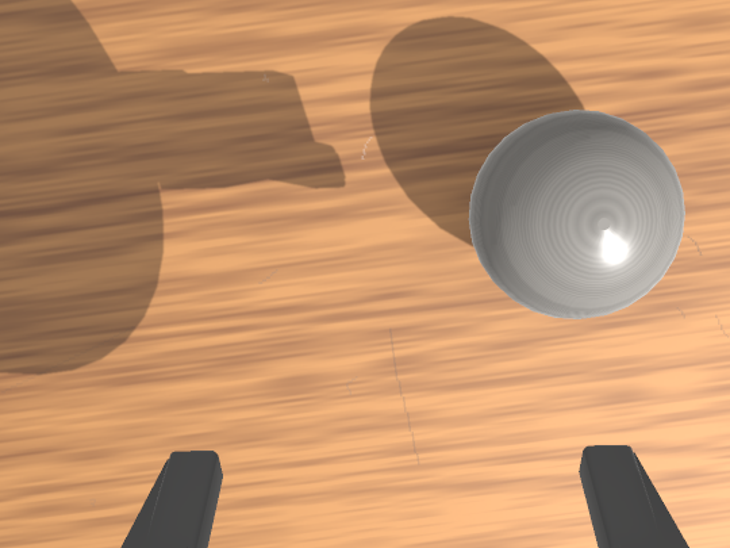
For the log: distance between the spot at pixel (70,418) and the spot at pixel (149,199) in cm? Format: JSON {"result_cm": 5.7}
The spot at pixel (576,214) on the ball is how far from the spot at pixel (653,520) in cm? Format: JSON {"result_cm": 5.3}
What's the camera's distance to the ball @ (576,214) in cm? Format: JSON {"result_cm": 13.1}
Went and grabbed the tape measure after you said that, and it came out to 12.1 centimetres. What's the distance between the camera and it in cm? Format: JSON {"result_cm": 12.1}
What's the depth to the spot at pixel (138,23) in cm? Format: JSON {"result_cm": 15.6}
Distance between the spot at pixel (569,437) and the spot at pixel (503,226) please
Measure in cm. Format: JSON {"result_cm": 6.4}
